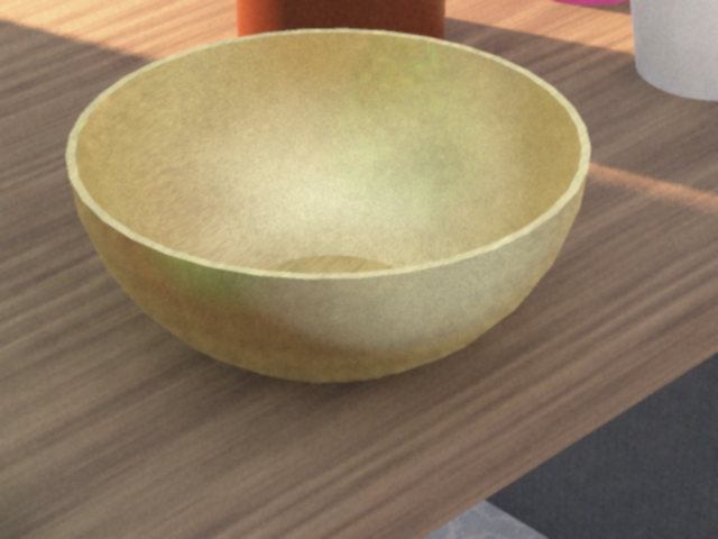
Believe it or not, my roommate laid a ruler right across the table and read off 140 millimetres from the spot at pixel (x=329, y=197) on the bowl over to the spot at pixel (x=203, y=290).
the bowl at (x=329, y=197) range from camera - 766 millimetres.
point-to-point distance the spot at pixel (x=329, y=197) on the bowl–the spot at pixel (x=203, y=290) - 140 millimetres.
